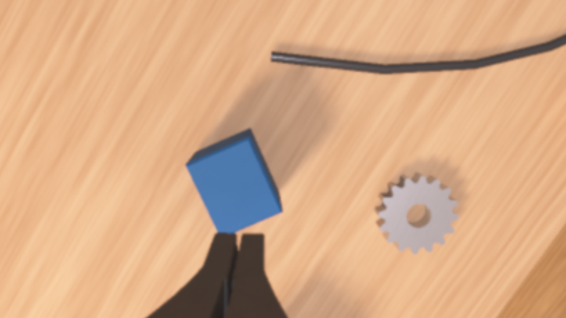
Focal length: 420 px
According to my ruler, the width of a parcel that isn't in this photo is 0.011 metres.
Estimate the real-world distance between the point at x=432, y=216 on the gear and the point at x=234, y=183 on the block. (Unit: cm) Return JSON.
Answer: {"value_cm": 10.5}
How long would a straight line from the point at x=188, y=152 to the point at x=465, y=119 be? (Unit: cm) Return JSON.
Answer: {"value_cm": 14.3}
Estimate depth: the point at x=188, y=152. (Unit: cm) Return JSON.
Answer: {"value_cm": 21.4}
